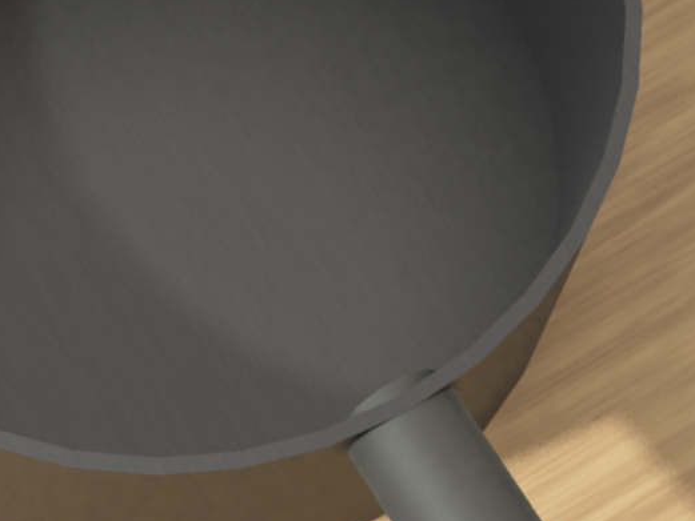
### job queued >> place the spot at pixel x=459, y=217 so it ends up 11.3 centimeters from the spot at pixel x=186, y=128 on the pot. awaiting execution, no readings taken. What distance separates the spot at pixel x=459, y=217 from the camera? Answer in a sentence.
The distance from the camera to the spot at pixel x=459, y=217 is 59.7 centimeters.

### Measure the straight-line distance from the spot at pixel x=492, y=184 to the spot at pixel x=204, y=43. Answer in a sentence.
Taking depth into account, the spot at pixel x=492, y=184 and the spot at pixel x=204, y=43 are 6.8 centimeters apart.

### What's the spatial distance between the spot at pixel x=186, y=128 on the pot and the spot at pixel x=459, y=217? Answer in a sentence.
Measured in 3D, the distance from the spot at pixel x=186, y=128 on the pot to the spot at pixel x=459, y=217 is 6 centimeters.

